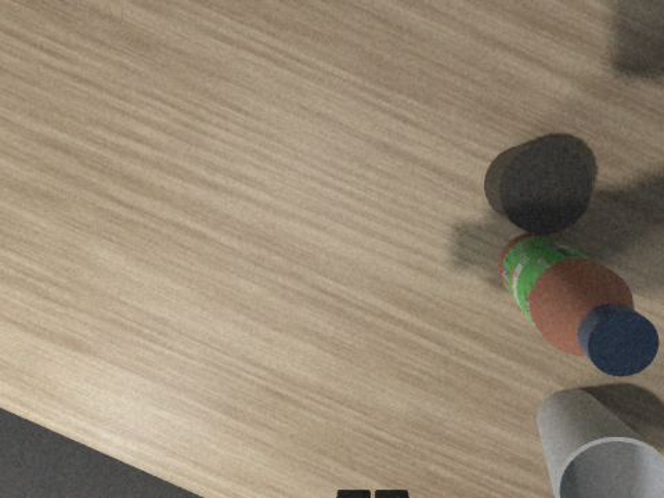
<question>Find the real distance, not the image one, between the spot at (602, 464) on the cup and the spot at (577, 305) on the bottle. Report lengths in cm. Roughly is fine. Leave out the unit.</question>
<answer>19</answer>
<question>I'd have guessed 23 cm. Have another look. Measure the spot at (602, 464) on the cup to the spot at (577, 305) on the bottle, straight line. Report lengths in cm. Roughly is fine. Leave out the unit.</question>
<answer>19</answer>
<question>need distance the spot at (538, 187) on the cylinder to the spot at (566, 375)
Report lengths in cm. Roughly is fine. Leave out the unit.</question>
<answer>16</answer>
